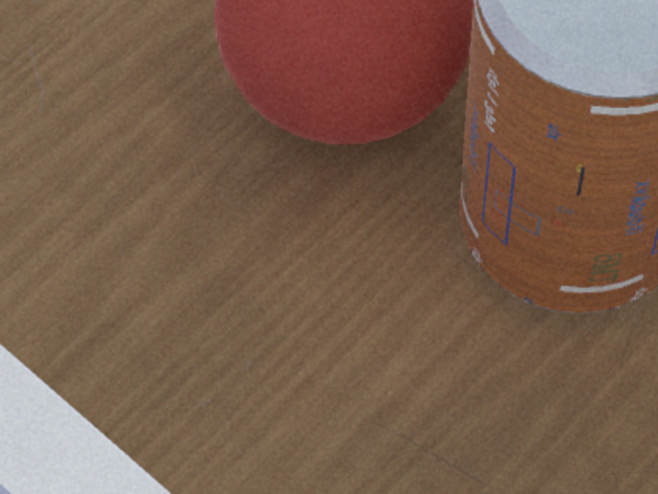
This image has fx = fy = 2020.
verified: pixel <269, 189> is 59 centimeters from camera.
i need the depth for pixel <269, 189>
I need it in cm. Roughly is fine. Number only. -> 59
